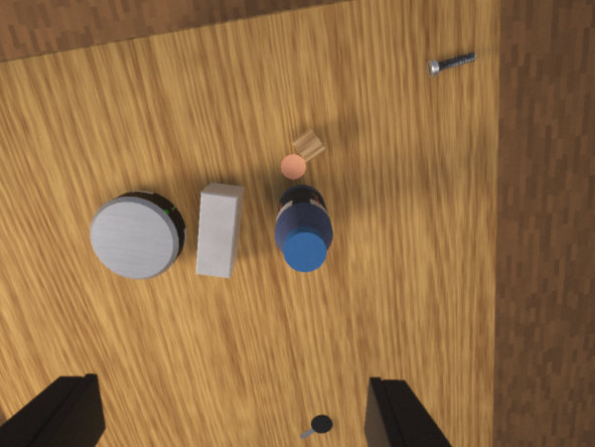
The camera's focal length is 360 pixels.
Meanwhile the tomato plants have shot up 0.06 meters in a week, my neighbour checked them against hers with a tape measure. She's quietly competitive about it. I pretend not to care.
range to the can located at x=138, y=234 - 0.34 meters.
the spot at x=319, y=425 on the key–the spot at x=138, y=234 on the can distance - 0.32 meters.
